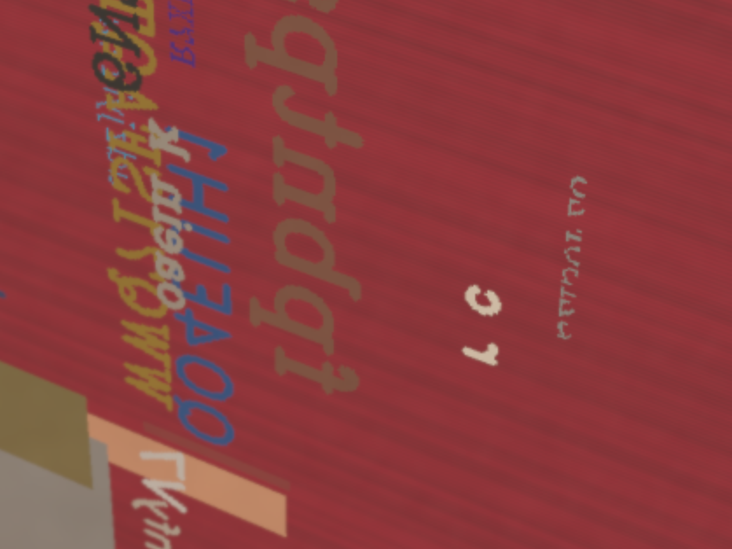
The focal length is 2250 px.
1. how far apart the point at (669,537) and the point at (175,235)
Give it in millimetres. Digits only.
66
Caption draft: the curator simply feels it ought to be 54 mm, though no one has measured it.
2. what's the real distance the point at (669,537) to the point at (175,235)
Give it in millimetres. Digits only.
66
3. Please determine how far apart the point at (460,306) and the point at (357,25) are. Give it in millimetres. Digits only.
35
